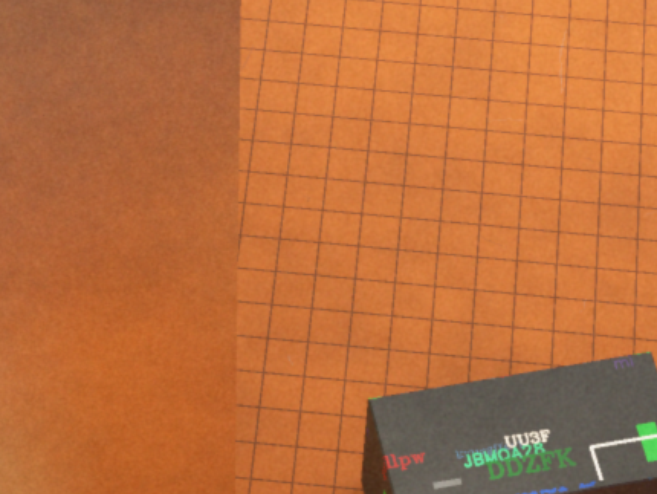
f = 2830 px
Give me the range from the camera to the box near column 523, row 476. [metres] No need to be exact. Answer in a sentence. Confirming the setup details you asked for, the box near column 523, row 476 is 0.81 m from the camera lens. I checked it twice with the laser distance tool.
The box near column 523, row 476 has a depth from the camera of 0.81 m.
